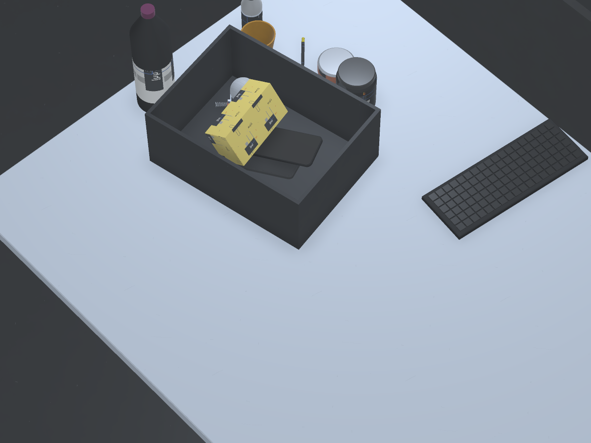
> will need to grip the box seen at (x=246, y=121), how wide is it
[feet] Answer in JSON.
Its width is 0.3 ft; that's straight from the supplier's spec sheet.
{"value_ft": 0.3}
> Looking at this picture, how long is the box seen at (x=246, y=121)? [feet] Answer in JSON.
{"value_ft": 0.5}
